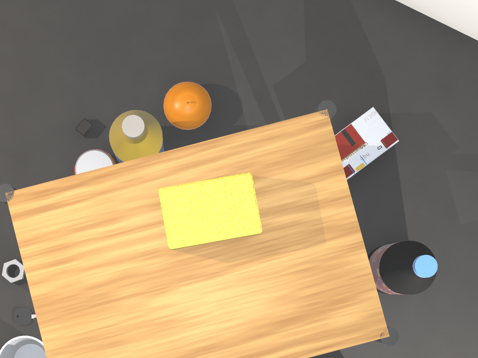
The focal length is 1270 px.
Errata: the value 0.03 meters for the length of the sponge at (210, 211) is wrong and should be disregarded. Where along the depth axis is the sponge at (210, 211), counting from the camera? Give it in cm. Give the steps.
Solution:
Physical size ~ 10.6 cm
Endpoints: (163, 219), (256, 202)
Size in pixels = sqrt((256 - 163)**2 + (219 - 202)**2) = 95 px
Distance = focal length * physical size / size in pixels = 1270 * 10.6 / 95 = 141.7 cm
